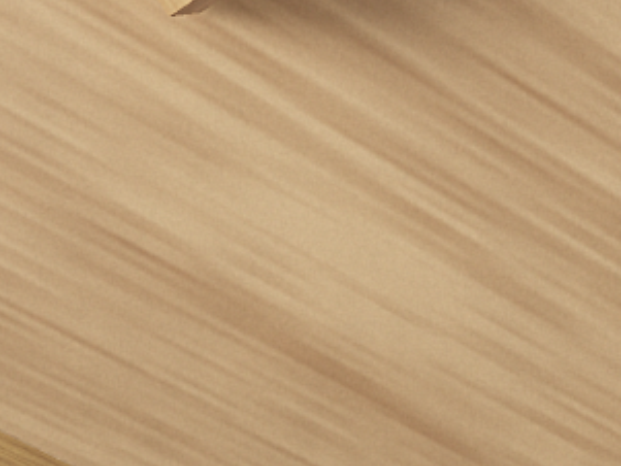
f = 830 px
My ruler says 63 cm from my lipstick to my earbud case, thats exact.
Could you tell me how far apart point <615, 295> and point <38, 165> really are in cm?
11.5 cm.
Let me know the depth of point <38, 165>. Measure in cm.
16 cm.
